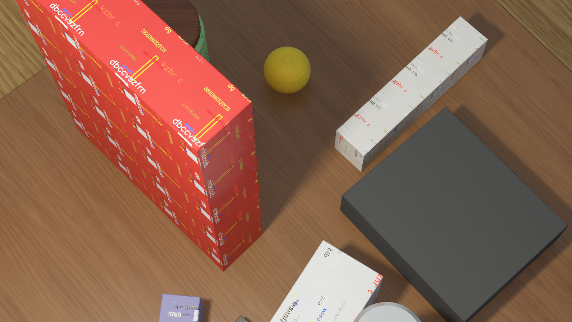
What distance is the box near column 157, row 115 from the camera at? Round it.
0.76 metres
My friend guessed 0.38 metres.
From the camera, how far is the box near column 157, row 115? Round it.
0.76 metres
